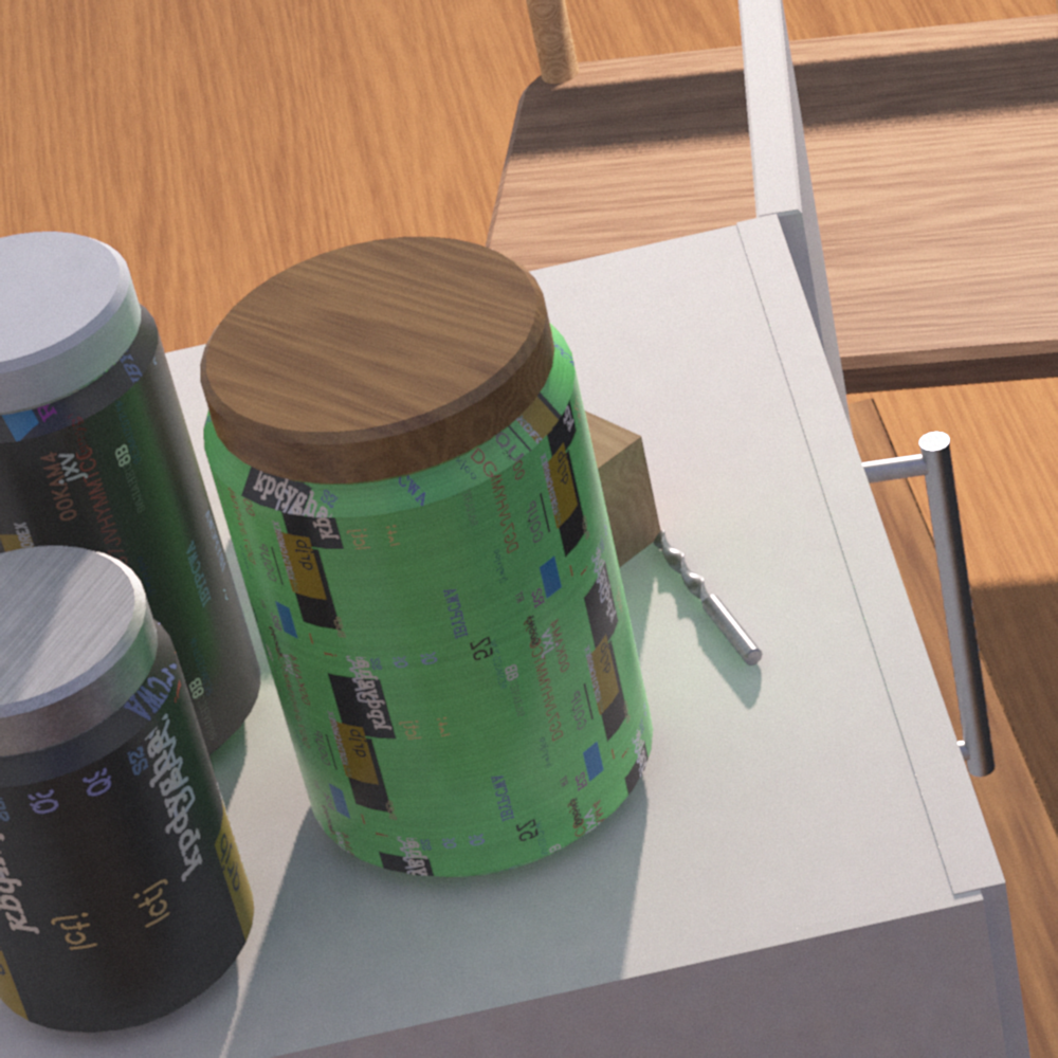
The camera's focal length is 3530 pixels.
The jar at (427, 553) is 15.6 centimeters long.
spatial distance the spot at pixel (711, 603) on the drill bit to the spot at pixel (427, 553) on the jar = 14.6 centimeters
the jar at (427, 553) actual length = 15.6 centimeters
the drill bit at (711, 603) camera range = 92.9 centimeters
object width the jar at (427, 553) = 8.8 centimeters
